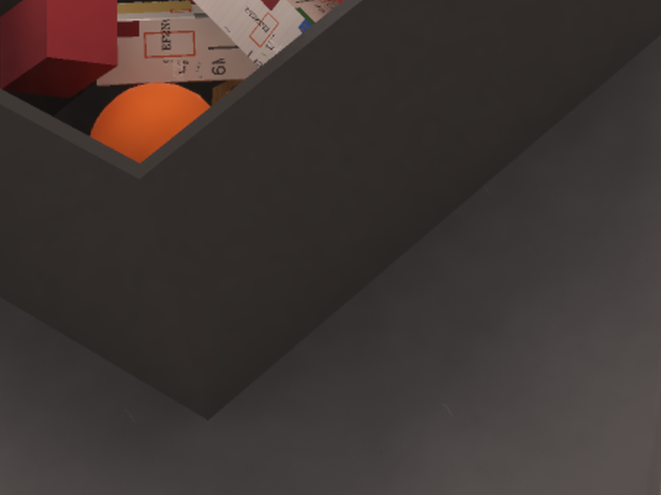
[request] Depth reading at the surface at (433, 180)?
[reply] Maybe 1.85 m.
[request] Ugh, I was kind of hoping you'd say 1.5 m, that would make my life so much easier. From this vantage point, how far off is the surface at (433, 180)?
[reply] About 1.85 m from the camera.
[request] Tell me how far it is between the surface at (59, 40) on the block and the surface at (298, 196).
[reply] 0.17 m
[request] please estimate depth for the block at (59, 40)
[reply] It's about 1.85 m away.
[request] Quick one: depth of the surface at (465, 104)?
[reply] It's about 1.85 m away.
